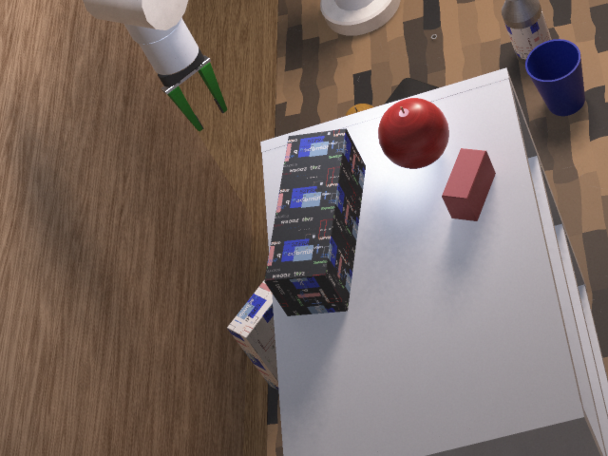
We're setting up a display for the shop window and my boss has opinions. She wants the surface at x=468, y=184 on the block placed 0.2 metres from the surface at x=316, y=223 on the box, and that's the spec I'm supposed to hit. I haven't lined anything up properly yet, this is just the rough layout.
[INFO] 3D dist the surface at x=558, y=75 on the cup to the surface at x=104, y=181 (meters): 0.78
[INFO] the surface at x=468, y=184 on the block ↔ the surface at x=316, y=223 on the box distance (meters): 0.17
